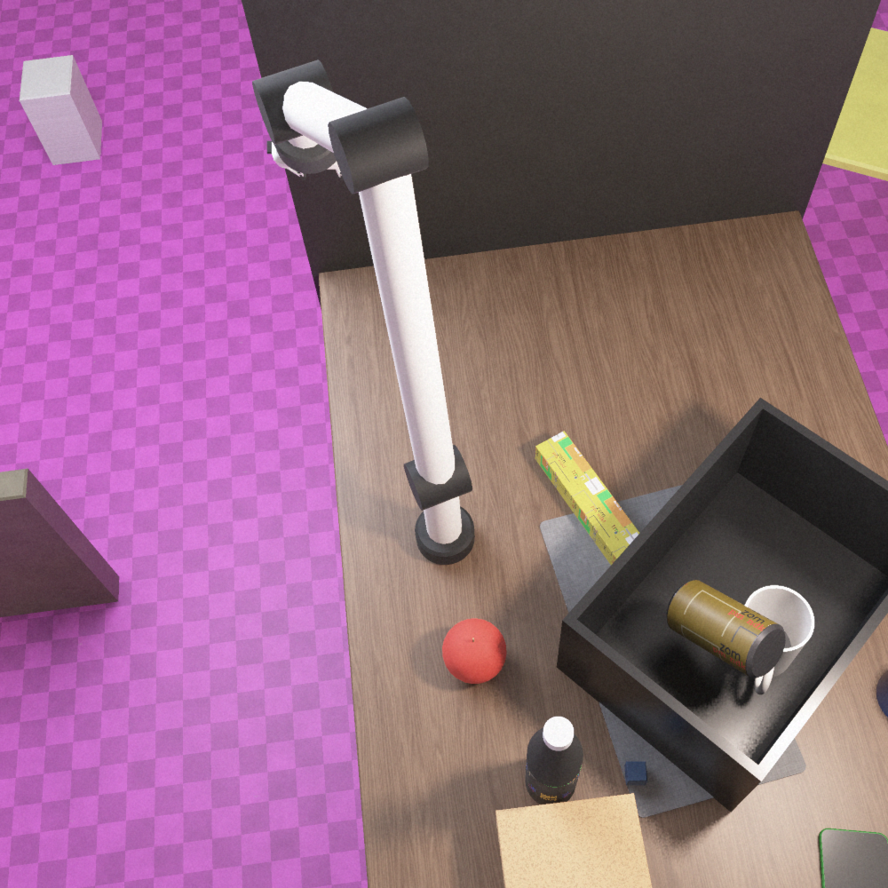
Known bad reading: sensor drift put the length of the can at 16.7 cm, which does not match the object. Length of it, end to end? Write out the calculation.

Distance ≈ 119.9 cm
Edge pixels: (672, 598), (779, 659)
Apparent size = √((779 - 672)² + (659 - 598)²) = 123 px
Focal length ≈ 1060 px
True size = distance · apparent size / focal length = 119.9 · 123 / 1060 = 13.9 cm
